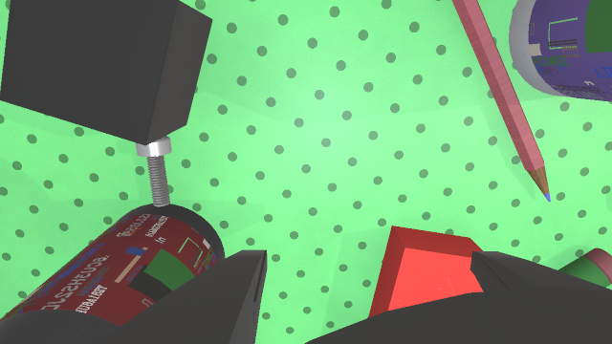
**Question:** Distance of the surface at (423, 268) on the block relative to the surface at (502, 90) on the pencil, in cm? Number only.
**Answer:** 8.9

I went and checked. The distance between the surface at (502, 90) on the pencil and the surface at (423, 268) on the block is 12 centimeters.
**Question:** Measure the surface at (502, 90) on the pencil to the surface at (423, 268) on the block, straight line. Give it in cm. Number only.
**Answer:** 12

